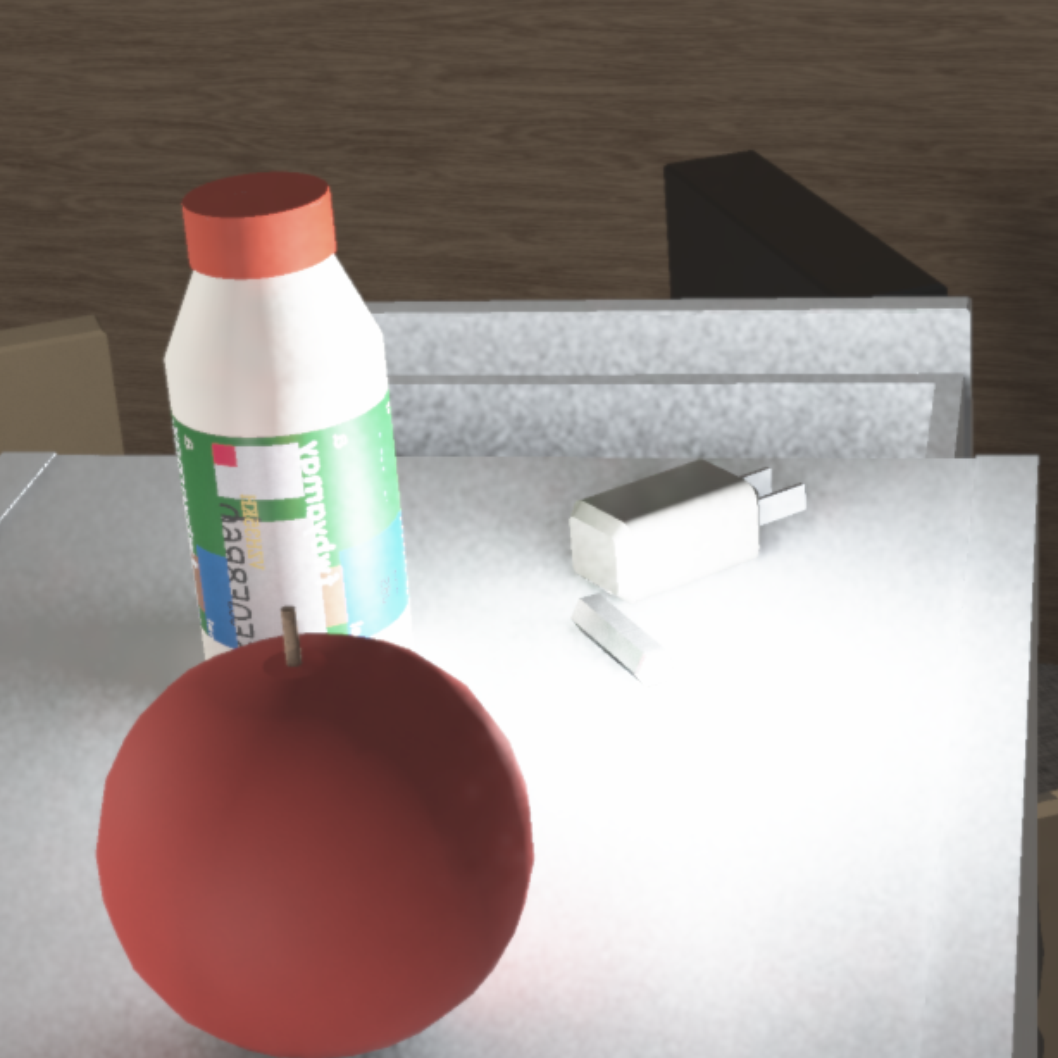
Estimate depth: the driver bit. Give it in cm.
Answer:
59.2 cm
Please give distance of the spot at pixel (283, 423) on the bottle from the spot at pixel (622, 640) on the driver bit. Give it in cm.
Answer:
8.9 cm
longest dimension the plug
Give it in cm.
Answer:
5.8 cm
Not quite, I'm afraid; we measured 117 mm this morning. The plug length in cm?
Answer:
11.7 cm
